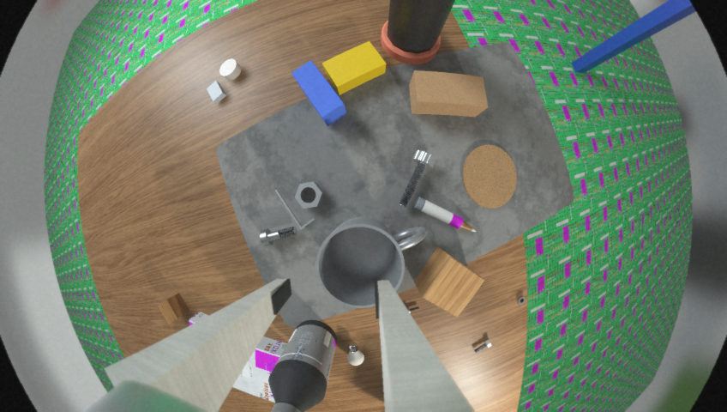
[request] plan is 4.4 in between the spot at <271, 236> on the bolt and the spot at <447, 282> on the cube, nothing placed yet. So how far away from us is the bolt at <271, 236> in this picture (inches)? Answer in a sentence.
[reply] Along the camera's viewing axis, the bolt at <271, 236> is 11.9 in out.
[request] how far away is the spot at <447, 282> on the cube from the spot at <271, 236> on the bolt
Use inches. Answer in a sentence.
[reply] The 3D distance between the spot at <271, 236> on the bolt and the spot at <447, 282> on the cube comes to 9.1 in.
